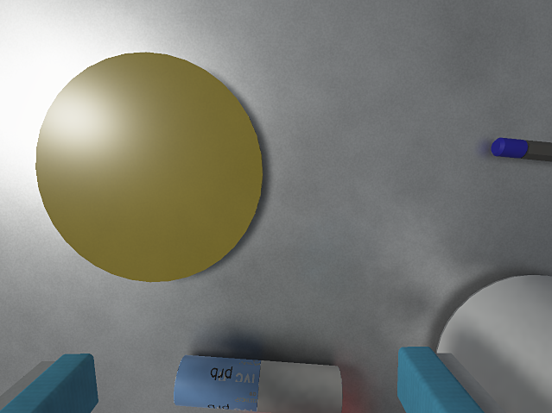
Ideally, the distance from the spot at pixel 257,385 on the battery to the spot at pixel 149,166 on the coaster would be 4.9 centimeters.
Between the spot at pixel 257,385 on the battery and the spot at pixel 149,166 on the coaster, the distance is 9.6 centimeters.
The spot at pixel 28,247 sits 13.4 centimeters from the camera.
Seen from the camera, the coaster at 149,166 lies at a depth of 12.5 centimeters.
